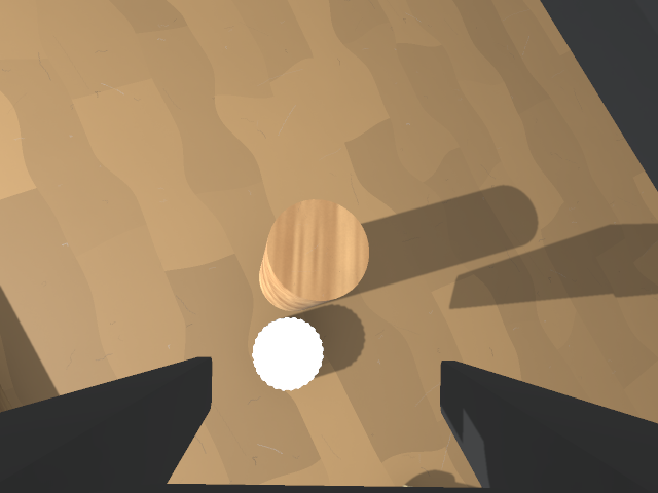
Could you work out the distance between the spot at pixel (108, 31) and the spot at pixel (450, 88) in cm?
23.7
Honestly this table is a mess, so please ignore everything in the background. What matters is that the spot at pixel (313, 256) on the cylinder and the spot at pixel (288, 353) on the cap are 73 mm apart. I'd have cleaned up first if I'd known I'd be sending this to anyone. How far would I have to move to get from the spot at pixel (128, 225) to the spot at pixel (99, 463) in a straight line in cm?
16.1
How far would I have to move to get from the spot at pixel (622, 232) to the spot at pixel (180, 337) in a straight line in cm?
33.1
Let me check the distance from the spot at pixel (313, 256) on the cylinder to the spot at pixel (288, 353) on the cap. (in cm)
7.3
